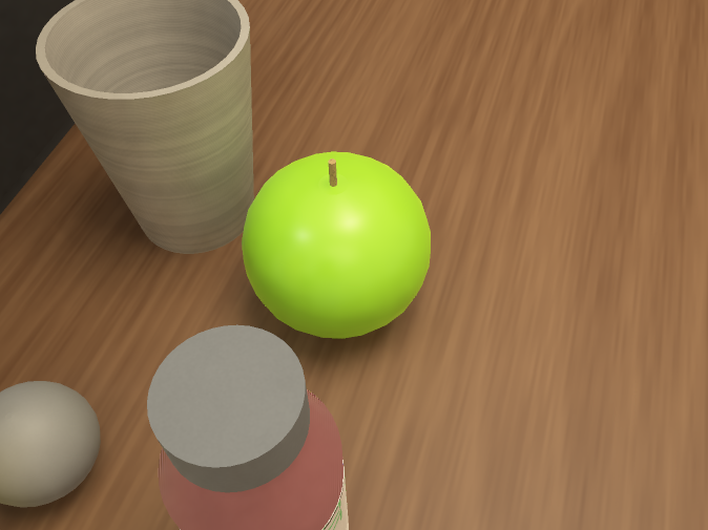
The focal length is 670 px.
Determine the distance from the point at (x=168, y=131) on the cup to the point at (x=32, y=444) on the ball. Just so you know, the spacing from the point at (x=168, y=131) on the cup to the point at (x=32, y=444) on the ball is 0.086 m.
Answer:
The stated value is 0.086 m.
